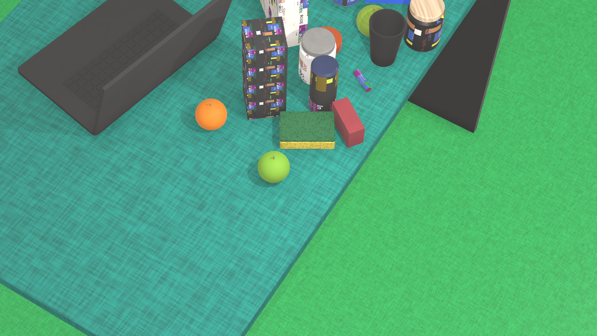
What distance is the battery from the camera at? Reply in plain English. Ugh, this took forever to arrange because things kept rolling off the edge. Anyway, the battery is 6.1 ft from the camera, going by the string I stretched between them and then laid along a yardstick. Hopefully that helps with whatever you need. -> In camera coordinates, the battery has a depth of 6.1 ft.
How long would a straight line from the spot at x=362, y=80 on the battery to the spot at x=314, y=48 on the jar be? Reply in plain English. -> The straight-line distance between the spot at x=362, y=80 on the battery and the spot at x=314, y=48 on the jar is 0.4 ft.
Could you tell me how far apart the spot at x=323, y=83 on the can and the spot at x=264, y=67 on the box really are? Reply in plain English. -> As the crow flies, the spot at x=323, y=83 on the can to the spot at x=264, y=67 on the box is 0.3 ft.
